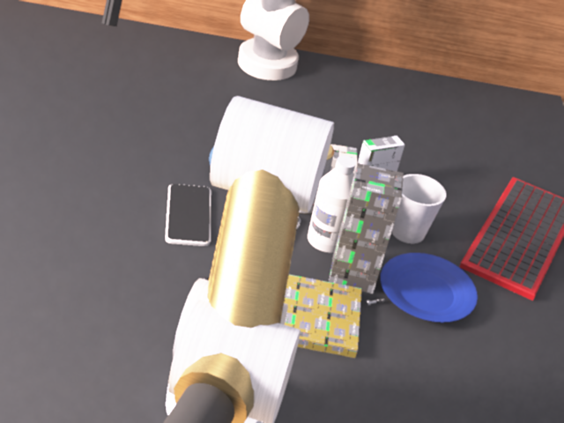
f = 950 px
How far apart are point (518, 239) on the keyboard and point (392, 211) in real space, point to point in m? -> 0.4
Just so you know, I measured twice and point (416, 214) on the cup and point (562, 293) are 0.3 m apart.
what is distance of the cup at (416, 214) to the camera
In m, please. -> 1.7
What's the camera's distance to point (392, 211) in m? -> 1.5
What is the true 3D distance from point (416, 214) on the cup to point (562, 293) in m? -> 0.3
